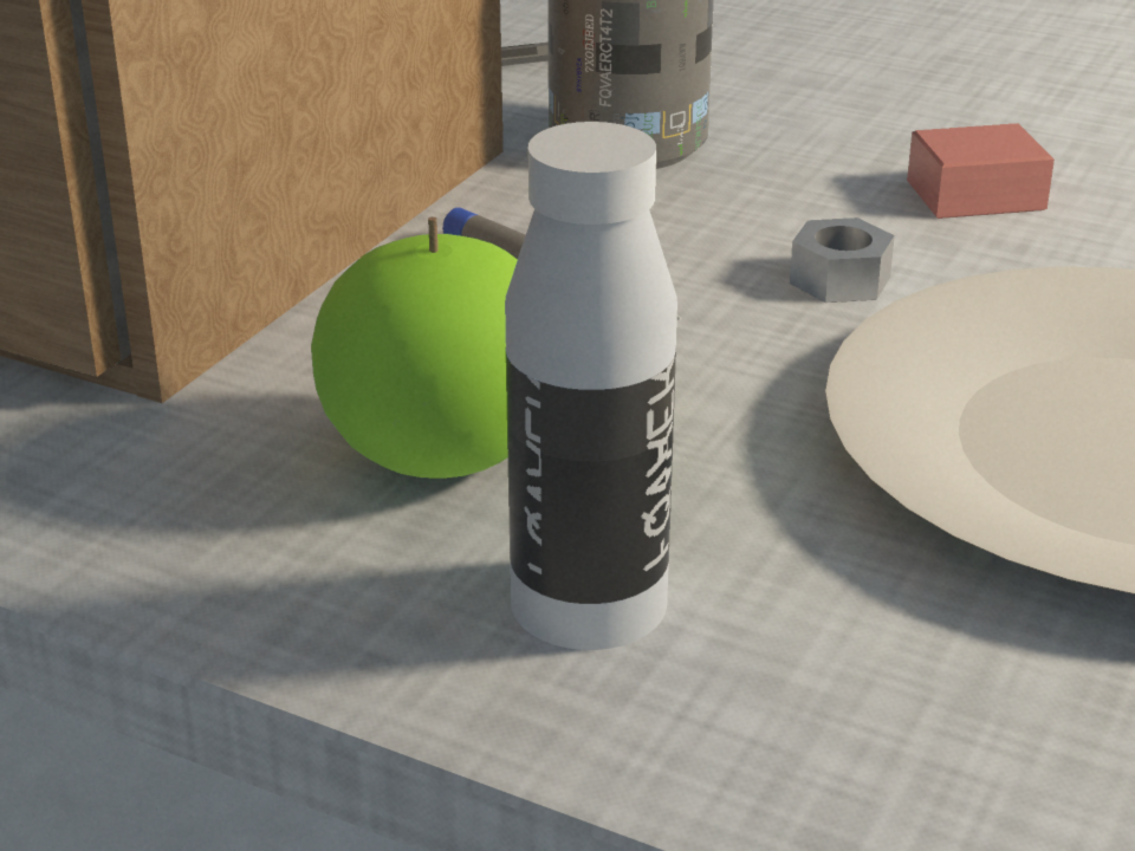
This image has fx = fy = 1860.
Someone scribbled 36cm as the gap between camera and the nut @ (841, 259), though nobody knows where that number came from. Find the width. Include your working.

Depth ≈ 65.3 cm
Opposite edges: (791, 256), (890, 263)
Span in pixels = √((890 - 791)² + (263 - 256)²) = 99 px
True span = depth · span in pixels / focal length = 65.3 · 99 / 1860 = 3.5 cm
